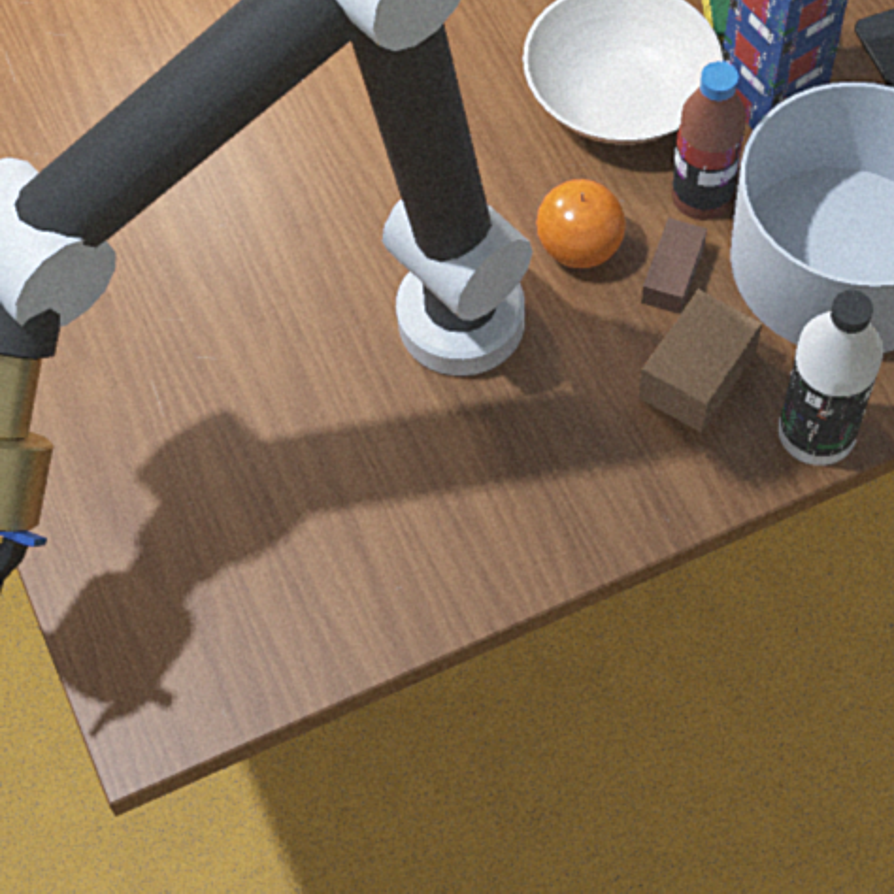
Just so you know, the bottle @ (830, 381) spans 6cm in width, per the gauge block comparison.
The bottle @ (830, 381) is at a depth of 140cm.
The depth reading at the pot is 163cm.
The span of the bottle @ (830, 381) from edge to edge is 6cm.
